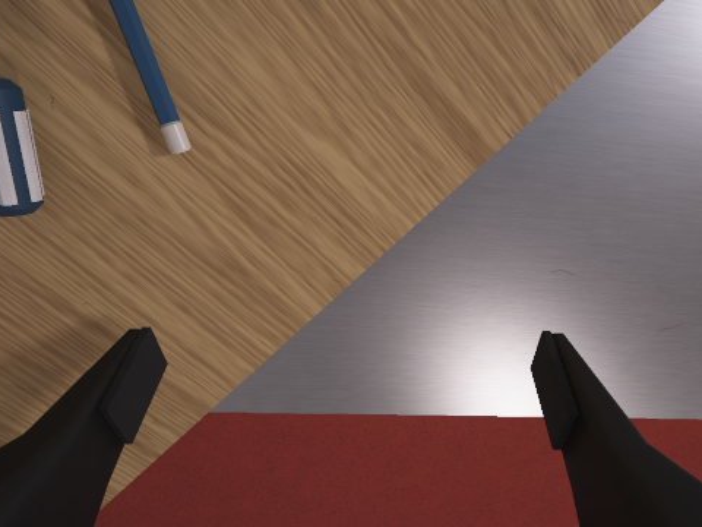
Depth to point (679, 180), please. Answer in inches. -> 8
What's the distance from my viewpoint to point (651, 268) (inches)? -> 8.6
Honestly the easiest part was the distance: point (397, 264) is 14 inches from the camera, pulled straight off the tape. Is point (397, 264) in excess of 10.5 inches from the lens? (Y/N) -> Y
